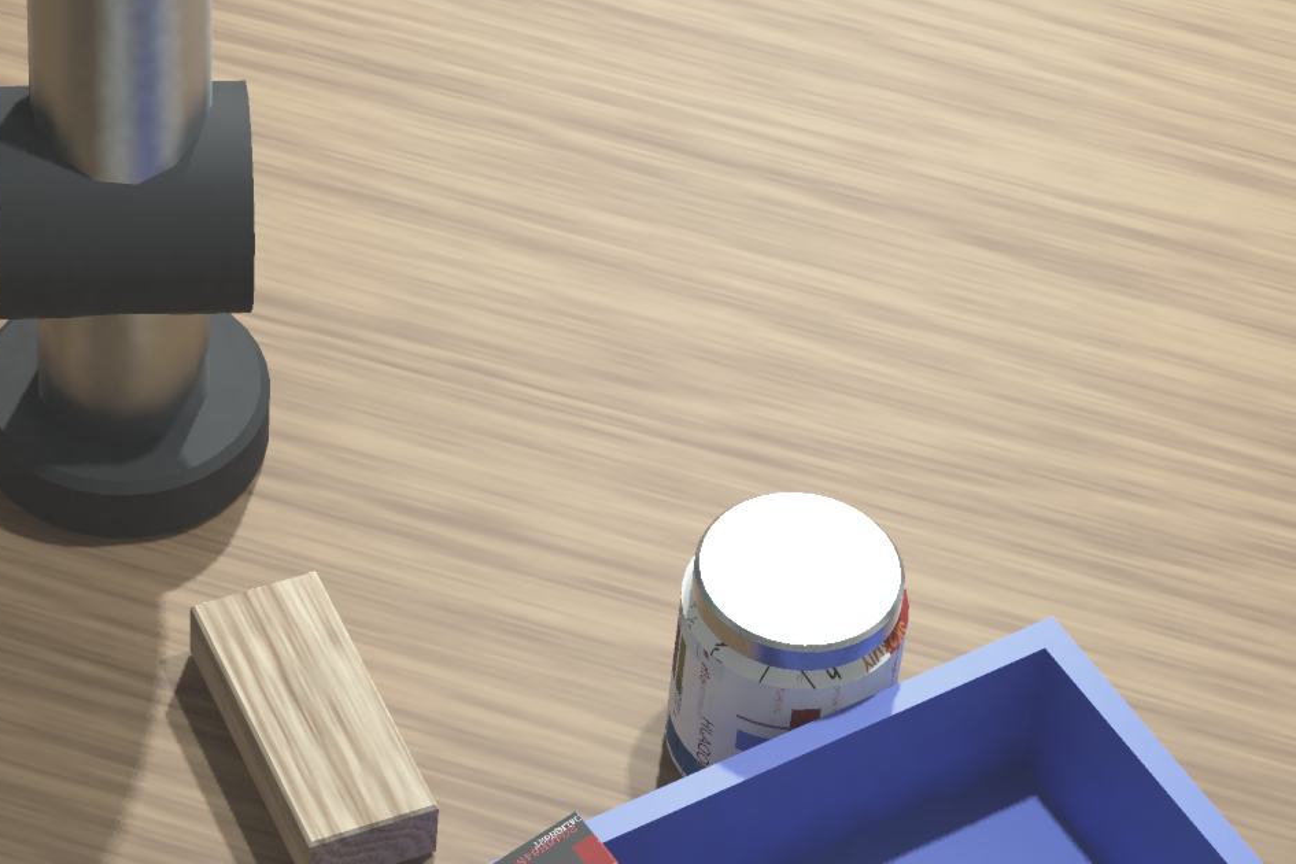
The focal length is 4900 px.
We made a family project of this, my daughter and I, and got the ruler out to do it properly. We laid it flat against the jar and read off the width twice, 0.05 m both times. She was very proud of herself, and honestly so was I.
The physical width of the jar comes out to 0.05 m.
